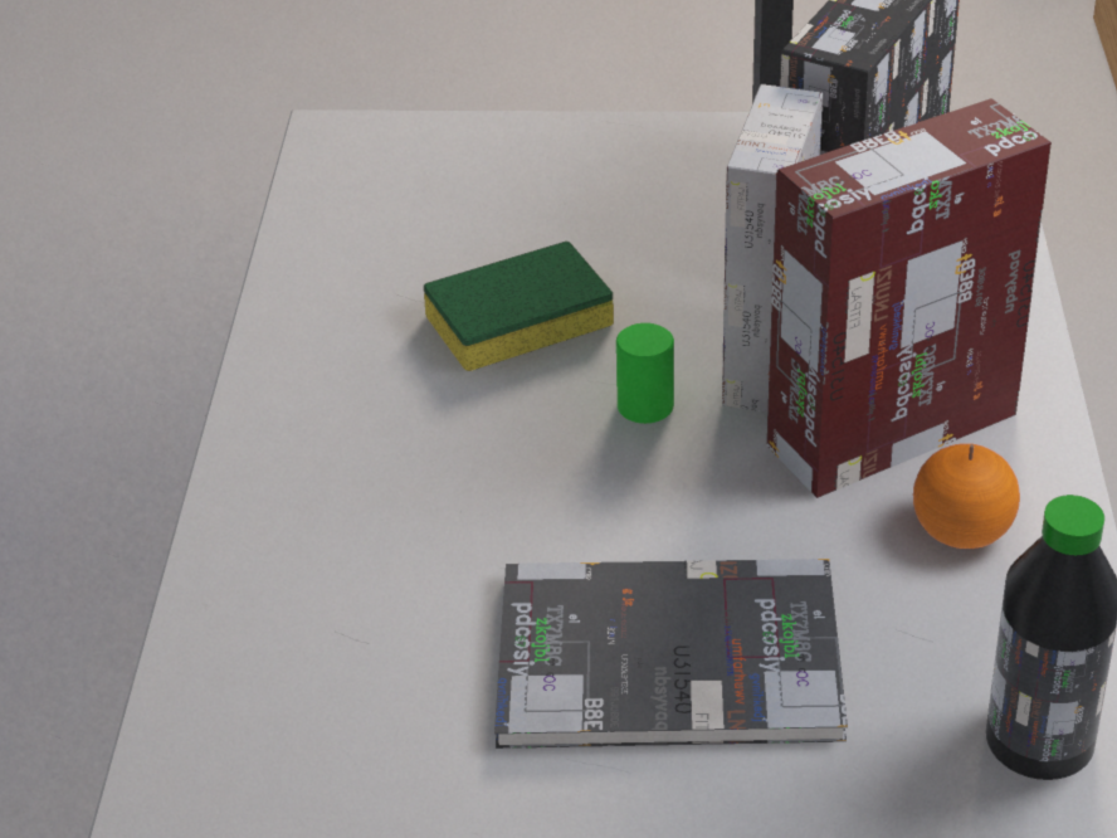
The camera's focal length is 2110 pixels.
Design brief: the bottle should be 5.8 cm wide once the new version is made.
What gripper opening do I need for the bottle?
~5.7 cm
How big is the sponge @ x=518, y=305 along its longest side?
~11.5 cm
